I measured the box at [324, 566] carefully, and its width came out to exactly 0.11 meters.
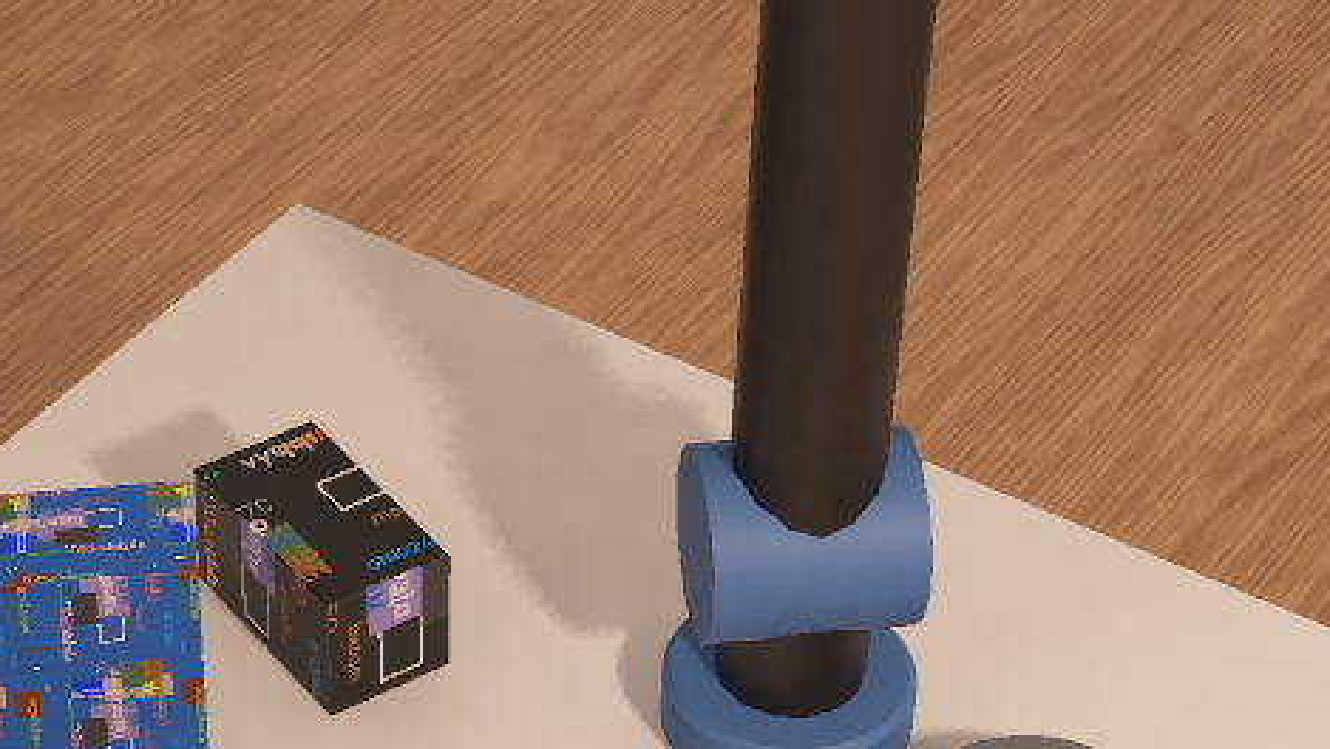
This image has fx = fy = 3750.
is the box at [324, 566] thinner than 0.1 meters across No
